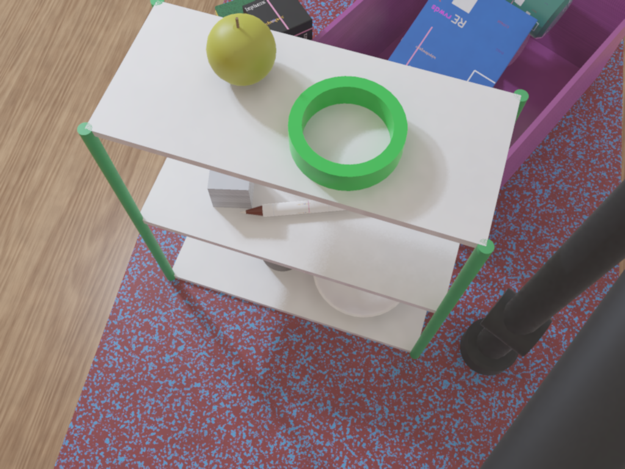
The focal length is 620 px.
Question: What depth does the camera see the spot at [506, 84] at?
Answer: Somewhere near 101 centimetres.

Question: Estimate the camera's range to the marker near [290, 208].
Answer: Maybe 69 centimetres.

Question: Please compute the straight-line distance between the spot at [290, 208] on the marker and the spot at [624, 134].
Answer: About 138 centimetres apart.

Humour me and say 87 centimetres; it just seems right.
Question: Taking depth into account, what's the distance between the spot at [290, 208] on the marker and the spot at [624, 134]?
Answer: Around 138 centimetres, point to point.

